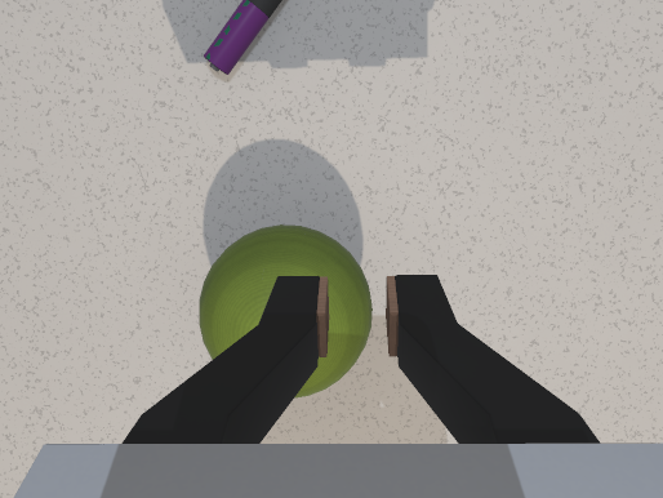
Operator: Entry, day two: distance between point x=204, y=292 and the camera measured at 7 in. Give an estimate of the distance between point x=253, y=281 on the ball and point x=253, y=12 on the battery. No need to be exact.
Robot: 3 in
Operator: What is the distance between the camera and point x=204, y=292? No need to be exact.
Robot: 7 in
